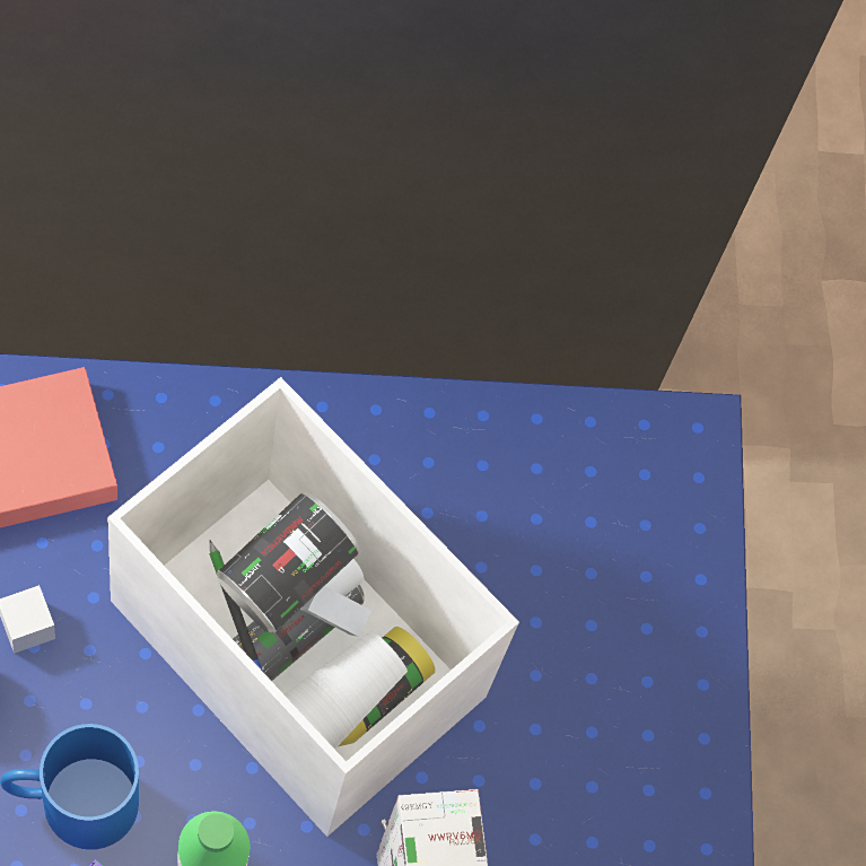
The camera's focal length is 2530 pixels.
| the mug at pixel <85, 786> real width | 10 centimetres |
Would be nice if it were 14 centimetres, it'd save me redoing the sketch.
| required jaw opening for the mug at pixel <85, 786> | 10 centimetres |
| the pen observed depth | 229 centimetres |
